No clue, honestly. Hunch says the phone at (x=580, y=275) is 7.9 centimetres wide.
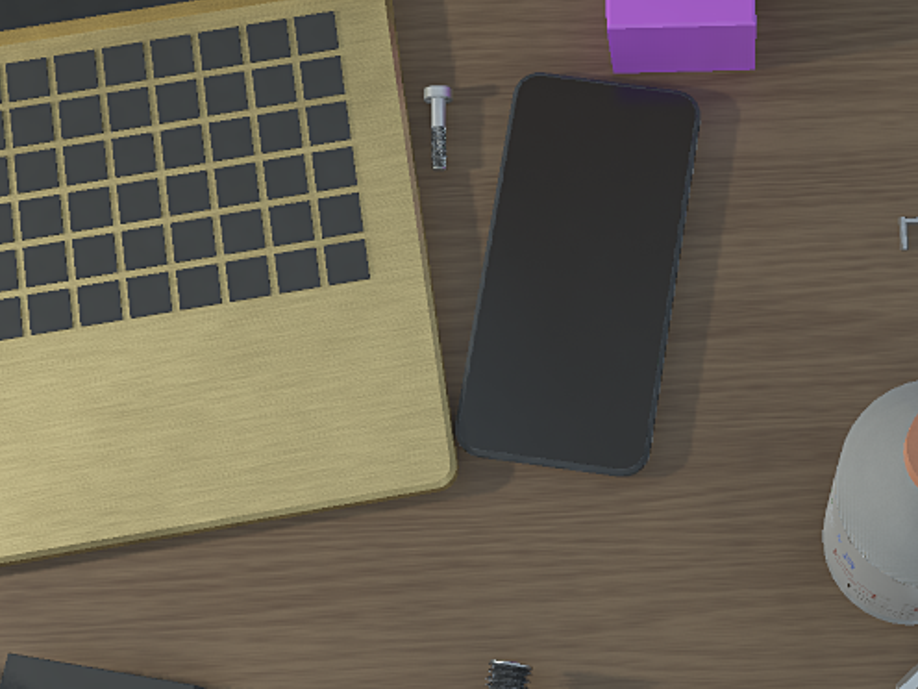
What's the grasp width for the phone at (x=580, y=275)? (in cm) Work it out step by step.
Distance from the camera: about 87.5 cm
Edges: (484, 259), (674, 288)
Size in the image = sqrt((674 - 484)^2 + (288 - 259)^2) = 192 px
Focal length: about 2270 px
Real size = distance from the camera * size in the image / focal length = 87.5 * 192 / 2270 = 7.4 cm
